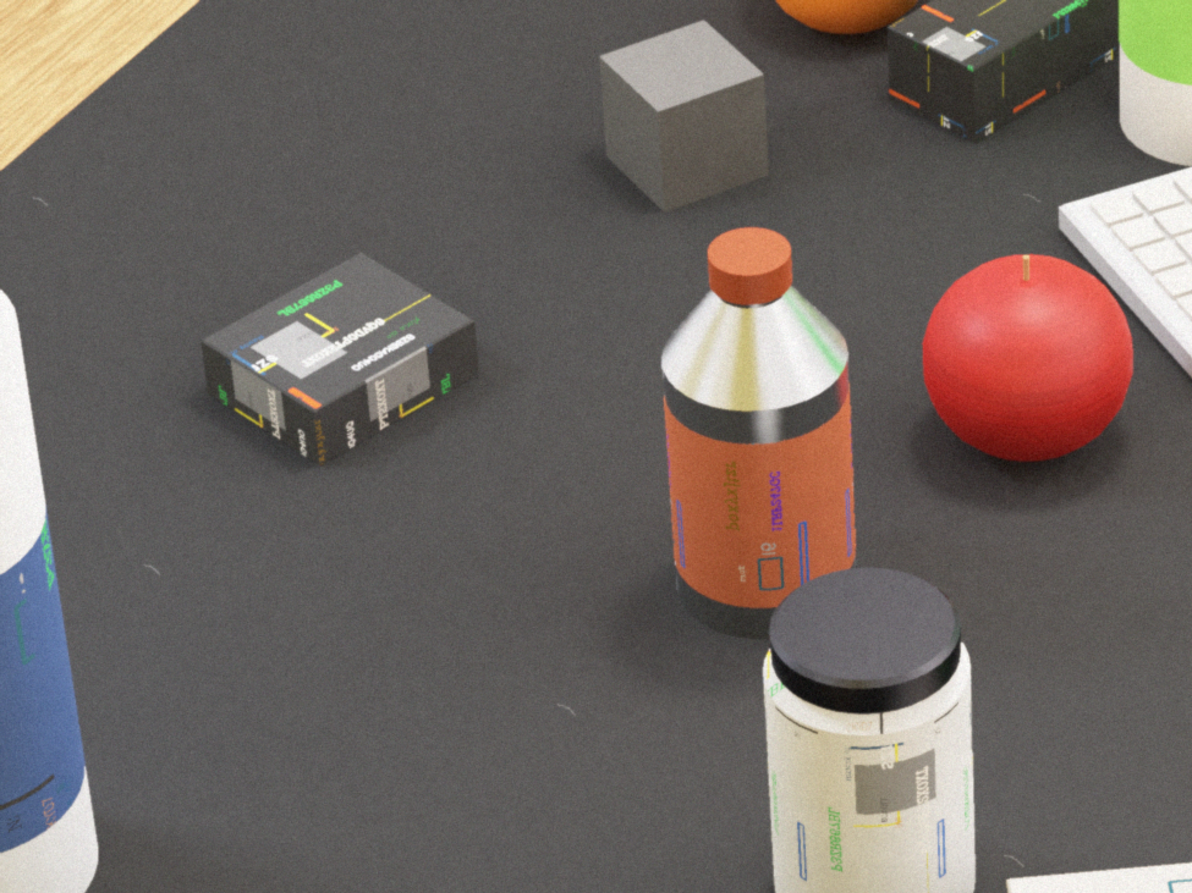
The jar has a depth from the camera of 1.84 m.
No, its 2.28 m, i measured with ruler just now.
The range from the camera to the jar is 2.28 m.
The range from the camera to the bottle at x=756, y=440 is 2.46 m.
